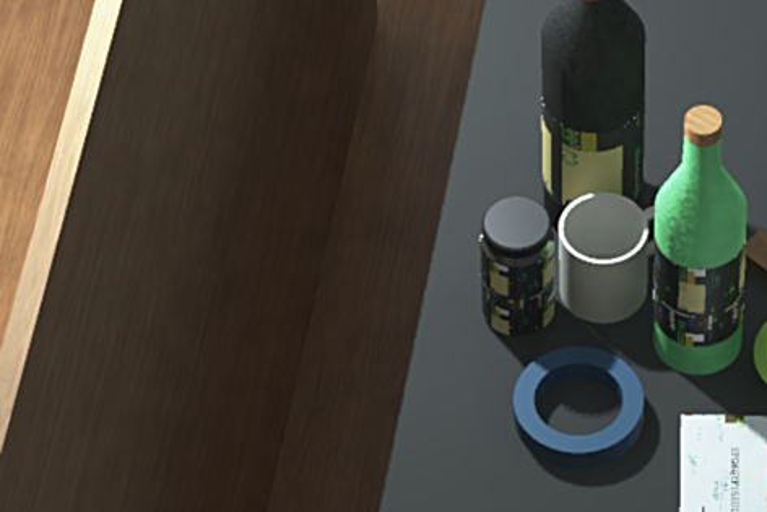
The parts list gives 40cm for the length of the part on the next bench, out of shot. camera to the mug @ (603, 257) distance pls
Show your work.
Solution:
Physical span: about 11.0 cm
Endpoints: (606, 194), (606, 322)
Span in pixels = 322 - 194 = 128 px
Focal length: about 5040 px
Depth = focal length * physical span / span in pixels = 5040 * 11.0 / 128 = 433.1 cm
